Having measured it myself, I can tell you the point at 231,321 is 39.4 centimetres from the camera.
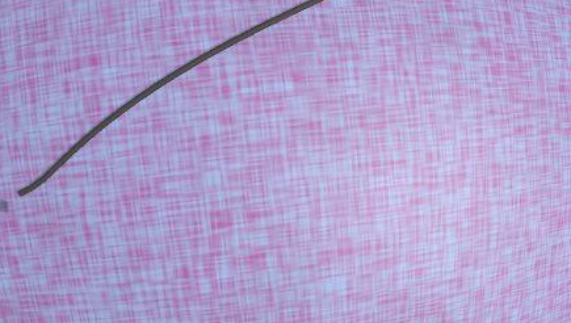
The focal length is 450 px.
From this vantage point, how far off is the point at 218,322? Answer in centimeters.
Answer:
39.2 centimetres
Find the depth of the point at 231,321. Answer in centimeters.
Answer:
39.4 centimetres
